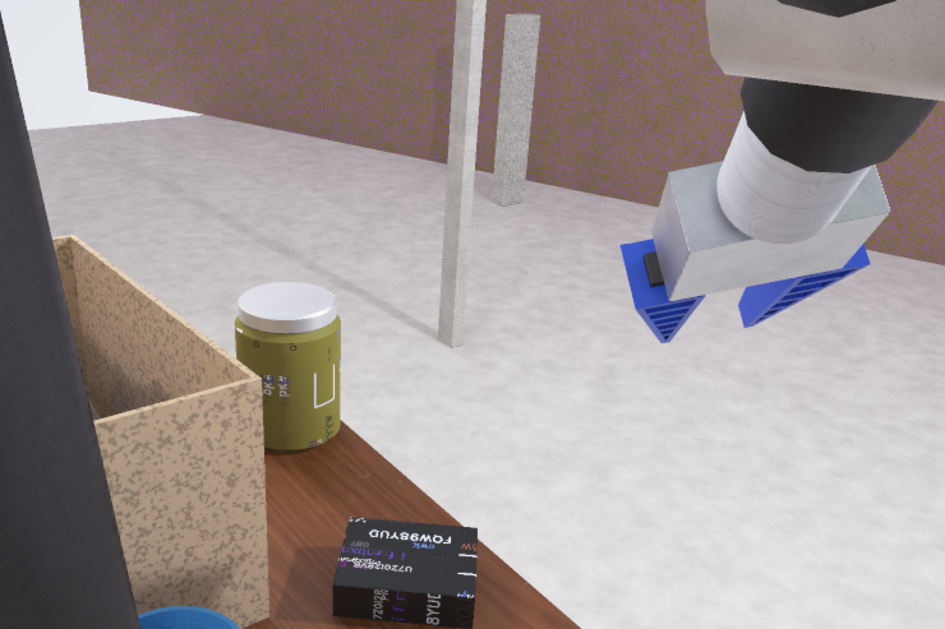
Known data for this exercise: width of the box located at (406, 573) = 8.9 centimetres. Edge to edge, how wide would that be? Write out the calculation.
Real span ≈ 8.9 cm (as stated)
There's nothing to calculate: the width is 8.9 cm.
